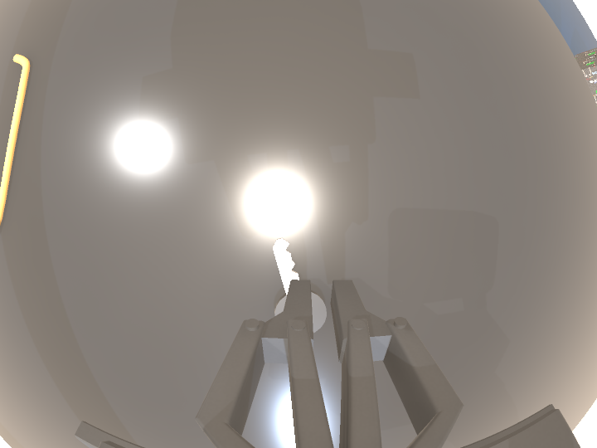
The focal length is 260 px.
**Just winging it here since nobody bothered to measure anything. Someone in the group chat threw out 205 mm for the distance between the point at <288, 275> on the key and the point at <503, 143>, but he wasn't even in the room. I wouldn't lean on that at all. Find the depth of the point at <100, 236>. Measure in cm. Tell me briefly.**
Close to 10.5 cm.

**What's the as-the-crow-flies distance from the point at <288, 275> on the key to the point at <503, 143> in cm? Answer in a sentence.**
I get 15.1 cm.

